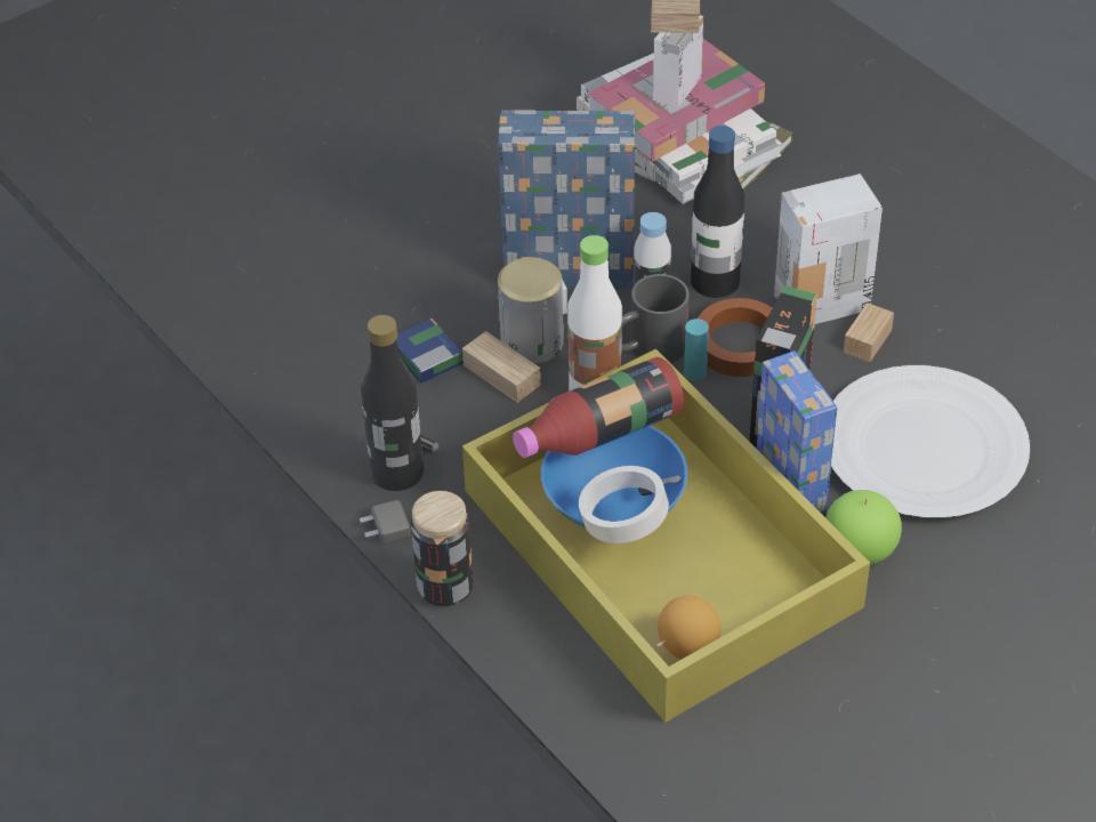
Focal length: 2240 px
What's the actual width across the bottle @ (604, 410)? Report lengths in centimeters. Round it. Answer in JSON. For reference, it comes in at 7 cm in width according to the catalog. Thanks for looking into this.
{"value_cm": 7}
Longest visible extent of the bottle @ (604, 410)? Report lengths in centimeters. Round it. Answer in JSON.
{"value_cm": 21}
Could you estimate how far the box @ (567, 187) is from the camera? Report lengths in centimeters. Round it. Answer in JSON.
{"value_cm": 277}
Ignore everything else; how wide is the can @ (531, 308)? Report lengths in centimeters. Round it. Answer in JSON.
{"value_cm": 8}
